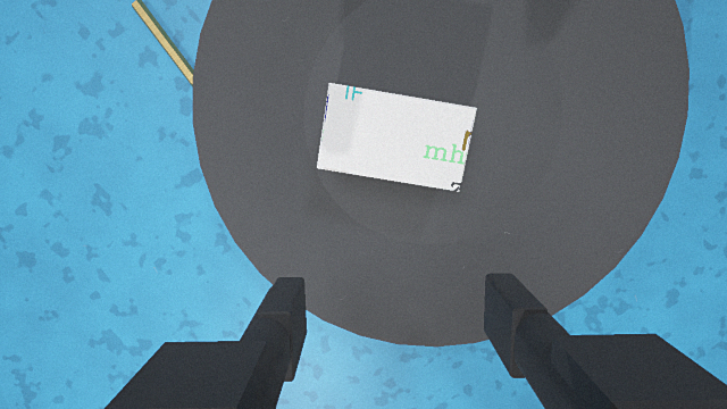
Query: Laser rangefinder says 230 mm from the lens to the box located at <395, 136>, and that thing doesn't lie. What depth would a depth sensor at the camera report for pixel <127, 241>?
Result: 304 mm.
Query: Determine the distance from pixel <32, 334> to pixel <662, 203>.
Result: 469 mm.
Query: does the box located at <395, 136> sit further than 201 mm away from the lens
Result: Yes.
